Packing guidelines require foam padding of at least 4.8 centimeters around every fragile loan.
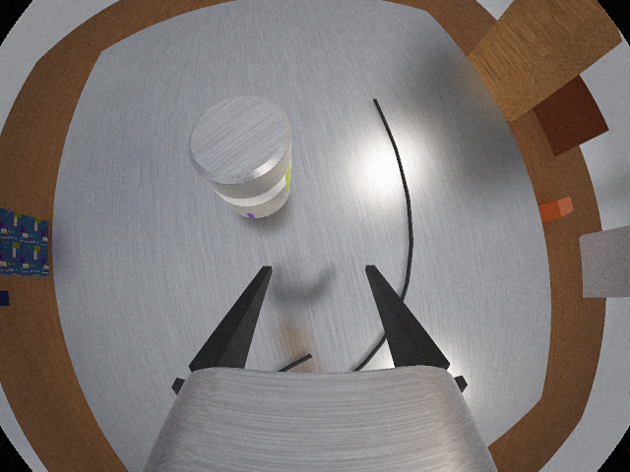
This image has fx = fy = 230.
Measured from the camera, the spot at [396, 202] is 25.8 centimeters away.
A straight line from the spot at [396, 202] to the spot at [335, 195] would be 7.5 centimeters long.
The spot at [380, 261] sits 24.7 centimeters from the camera.
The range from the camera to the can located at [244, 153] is 13.4 centimeters.
